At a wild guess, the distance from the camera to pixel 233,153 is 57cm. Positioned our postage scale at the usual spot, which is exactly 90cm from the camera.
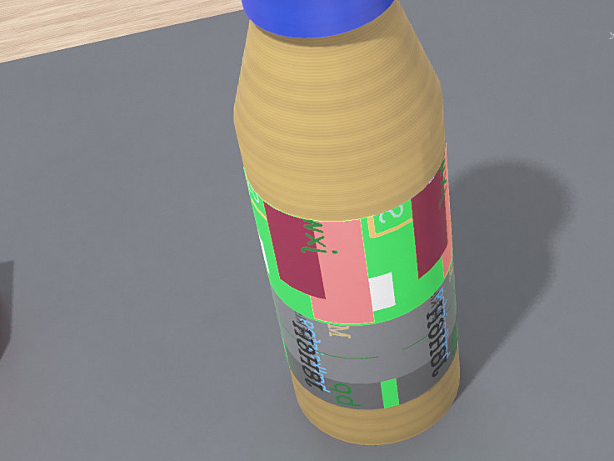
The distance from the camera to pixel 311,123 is 23cm.
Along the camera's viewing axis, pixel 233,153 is 38cm out.
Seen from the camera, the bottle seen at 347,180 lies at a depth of 23cm.
